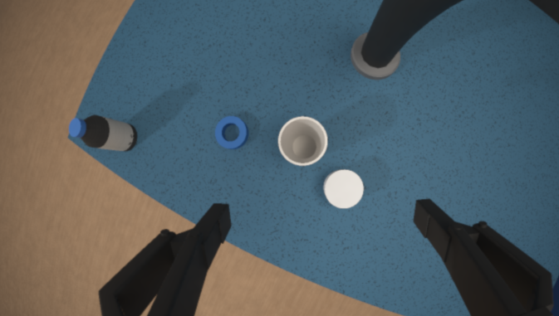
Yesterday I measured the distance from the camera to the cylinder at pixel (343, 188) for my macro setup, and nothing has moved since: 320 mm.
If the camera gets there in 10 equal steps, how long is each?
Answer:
32 mm
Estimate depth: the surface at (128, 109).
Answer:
392 mm
